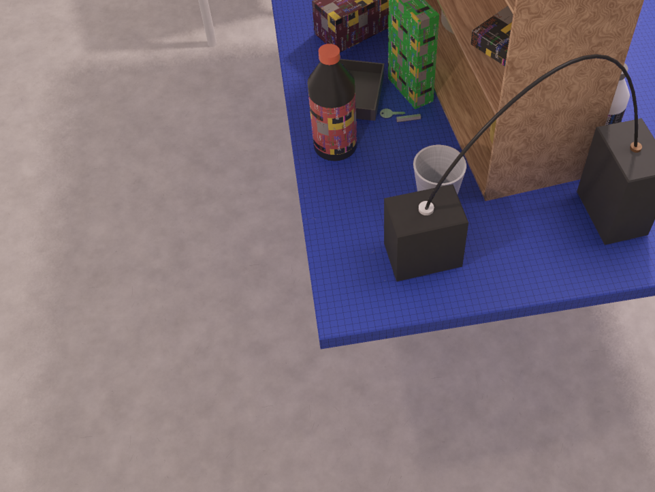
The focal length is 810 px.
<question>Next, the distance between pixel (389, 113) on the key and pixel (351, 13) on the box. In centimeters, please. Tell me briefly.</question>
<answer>roughly 19.5 cm</answer>
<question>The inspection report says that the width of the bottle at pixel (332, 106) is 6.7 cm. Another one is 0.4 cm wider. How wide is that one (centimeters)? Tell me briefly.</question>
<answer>It works out to 7.1 cm.</answer>
